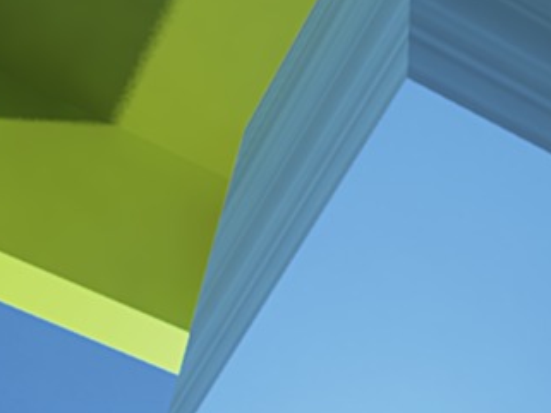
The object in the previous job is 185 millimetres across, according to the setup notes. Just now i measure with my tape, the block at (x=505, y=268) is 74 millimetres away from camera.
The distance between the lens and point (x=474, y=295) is 75 millimetres.
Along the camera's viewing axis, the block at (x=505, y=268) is 74 millimetres out.
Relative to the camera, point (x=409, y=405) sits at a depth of 81 millimetres.
